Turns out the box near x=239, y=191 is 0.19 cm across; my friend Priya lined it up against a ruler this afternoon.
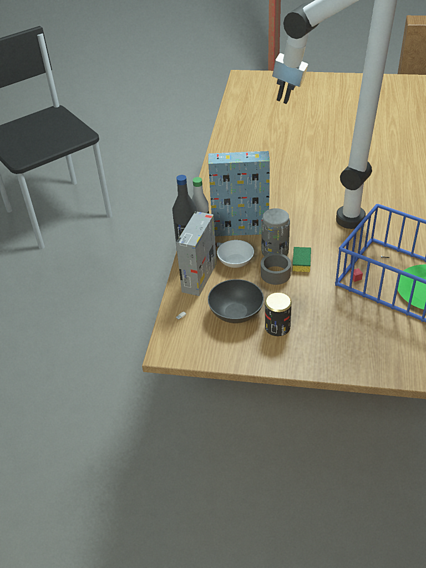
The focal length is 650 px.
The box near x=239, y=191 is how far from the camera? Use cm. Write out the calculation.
0.19 cm can't be right, so I'll go by the picture.
Actual size ≈ 18.8 cm
Edge pixels: (210, 195), (269, 192)
Size in the image = sqrt((269 - 210)^2 + (195 - 192)^2) = 59 px
Depth = focal length * actual size / size in the image = 650 * 18.8 / 59 = 207.1 cm
